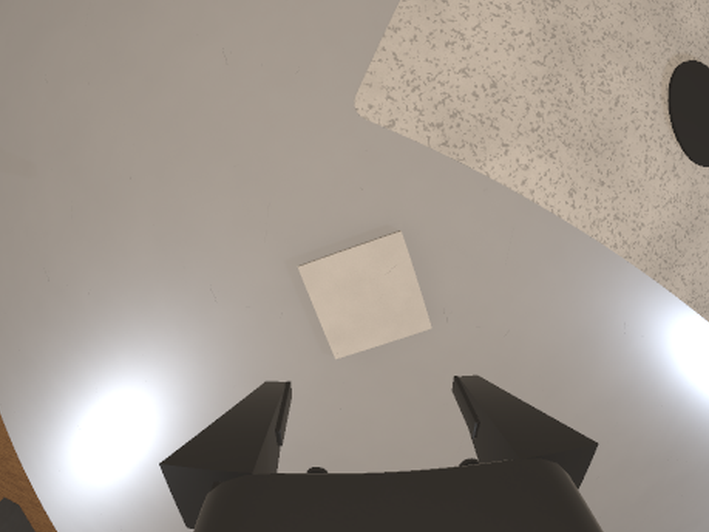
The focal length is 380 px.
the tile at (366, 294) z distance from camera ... 24.1 cm.
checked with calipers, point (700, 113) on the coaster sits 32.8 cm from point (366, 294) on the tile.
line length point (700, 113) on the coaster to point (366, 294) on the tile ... 32.8 cm.
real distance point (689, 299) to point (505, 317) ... 20.1 cm.
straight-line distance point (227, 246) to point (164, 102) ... 11.3 cm.
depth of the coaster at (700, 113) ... 21.6 cm.
